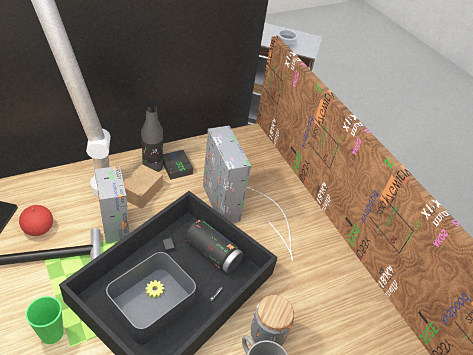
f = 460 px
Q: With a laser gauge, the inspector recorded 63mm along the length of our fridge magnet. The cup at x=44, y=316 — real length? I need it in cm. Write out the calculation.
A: Distance ≈ 96.0 cm
Opposite edges: (42, 296), (46, 343)
Span in pixels = √((46 - 42)² + (343 - 296)²) = 47 px
Actual span = distance × span in pixels / focal length = 96.0 × 47 / 460 = 9.8 cm
